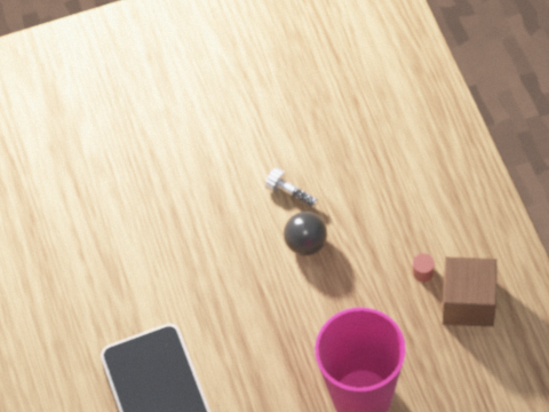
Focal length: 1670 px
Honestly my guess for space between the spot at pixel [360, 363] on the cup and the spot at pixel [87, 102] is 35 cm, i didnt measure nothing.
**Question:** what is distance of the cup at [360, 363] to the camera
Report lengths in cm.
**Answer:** Depth: 155 cm.

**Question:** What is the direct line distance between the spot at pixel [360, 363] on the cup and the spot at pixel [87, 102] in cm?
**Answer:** 41 cm or so.

